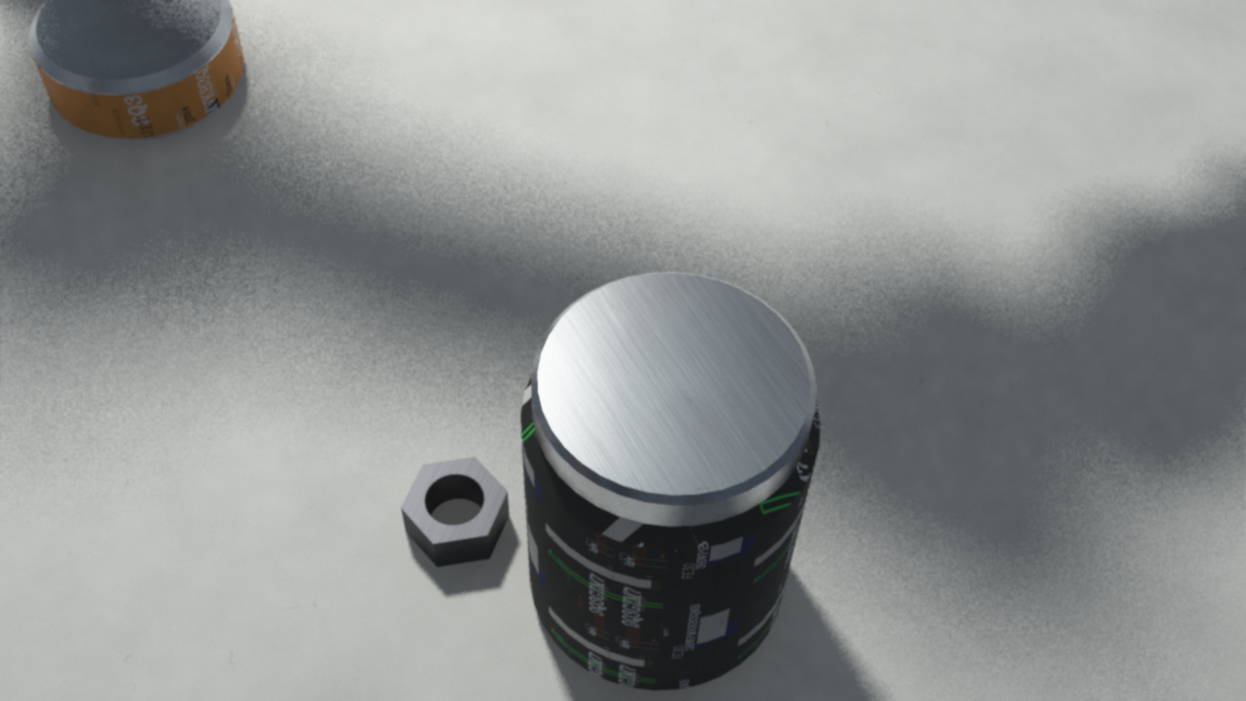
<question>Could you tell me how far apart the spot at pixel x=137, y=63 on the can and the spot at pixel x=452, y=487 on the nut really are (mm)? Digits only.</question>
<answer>236</answer>
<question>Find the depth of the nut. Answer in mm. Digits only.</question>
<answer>510</answer>
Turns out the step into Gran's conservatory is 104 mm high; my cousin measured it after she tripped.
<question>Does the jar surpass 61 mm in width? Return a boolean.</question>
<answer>True</answer>
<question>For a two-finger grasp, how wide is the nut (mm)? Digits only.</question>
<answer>36</answer>
